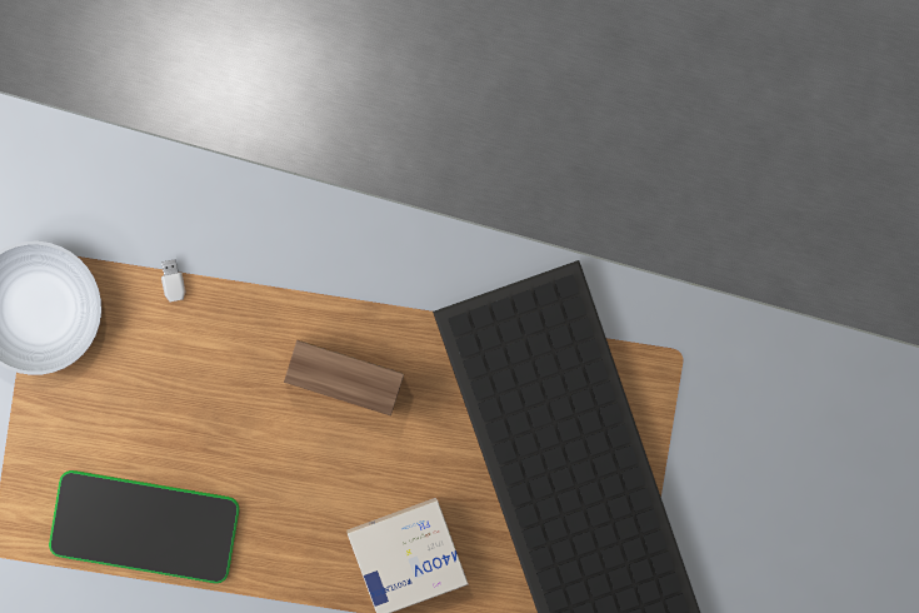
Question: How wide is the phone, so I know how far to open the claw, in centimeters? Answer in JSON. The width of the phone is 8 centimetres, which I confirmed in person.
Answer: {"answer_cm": 8}

